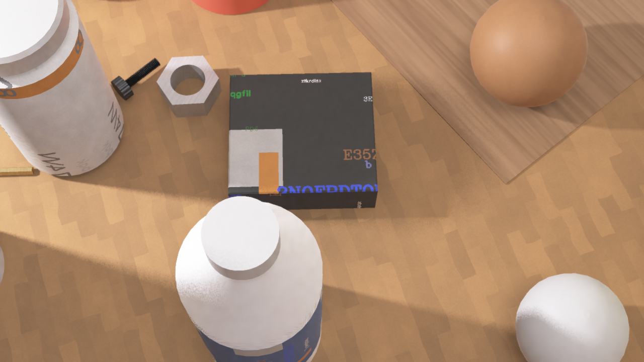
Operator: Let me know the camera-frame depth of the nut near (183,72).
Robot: Around 53.6 centimetres.
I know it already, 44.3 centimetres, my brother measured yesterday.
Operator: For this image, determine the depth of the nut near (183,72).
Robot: No need to estimate: it's 44.3 centimetres.
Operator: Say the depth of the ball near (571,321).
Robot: 35.6 centimetres.
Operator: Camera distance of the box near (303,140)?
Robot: That's 41.2 centimetres.
